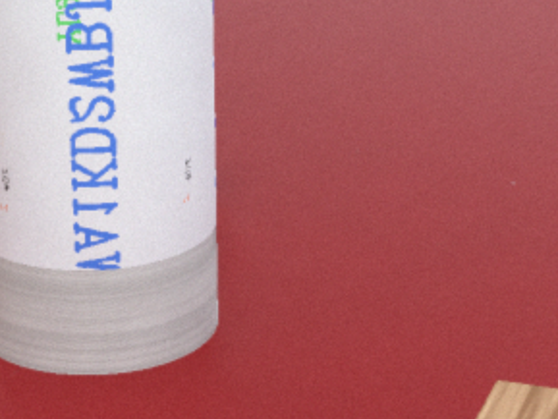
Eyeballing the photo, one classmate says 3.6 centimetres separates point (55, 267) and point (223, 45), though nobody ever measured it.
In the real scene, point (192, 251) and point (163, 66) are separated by 7.3 centimetres, point to point.
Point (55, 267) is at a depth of 81.9 centimetres.
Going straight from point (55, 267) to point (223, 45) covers 35.9 centimetres.
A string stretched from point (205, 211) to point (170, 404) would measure 7.2 centimetres.
